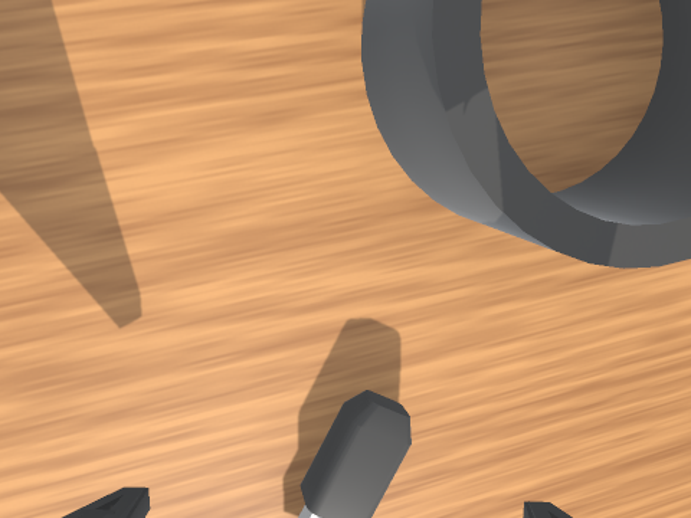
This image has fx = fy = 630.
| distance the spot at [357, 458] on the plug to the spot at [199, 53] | 4.1 in |
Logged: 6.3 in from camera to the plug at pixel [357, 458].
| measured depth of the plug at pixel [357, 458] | 6.3 in |
